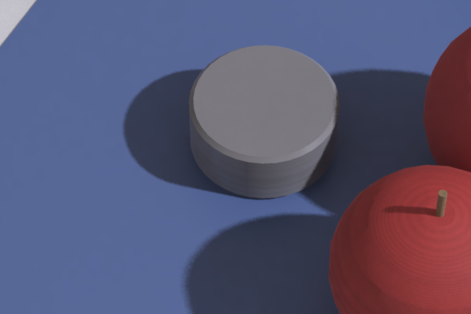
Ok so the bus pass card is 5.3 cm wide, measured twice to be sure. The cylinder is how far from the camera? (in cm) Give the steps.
True size: about 4.8 cm
Endpoints: (190, 121), (338, 121)
Size in the image = 338 - 190 = 148 px
Focal length: about 1790 px
Distance from the camera = focal length * true size / size in the image = 1790 * 4.8 / 148 = 58.1 cm
